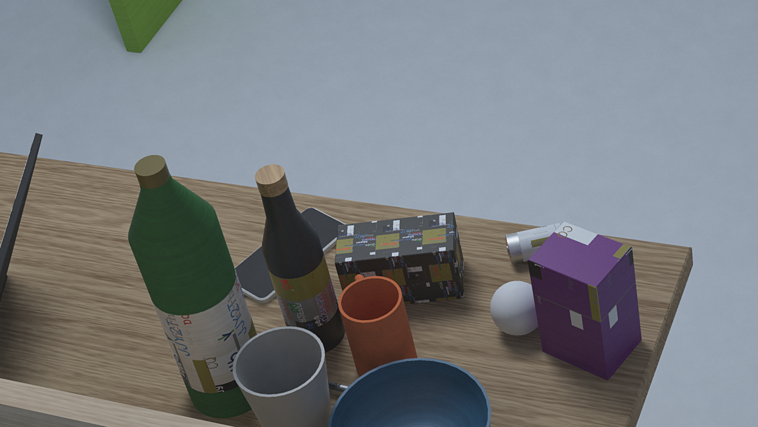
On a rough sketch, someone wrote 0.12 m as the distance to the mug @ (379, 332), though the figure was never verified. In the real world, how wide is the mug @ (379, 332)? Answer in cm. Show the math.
Depth ~ 157.5 cm
Edges: (345, 329), (406, 312)
Span in the image = sqrt((406 - 345)**2 + (329 - 312)**2) = 63 px
Focal length ~ 1560 px
Real span = depth * span in the image / focal length = 157.5 * 63 / 1560 = 6.4 cm
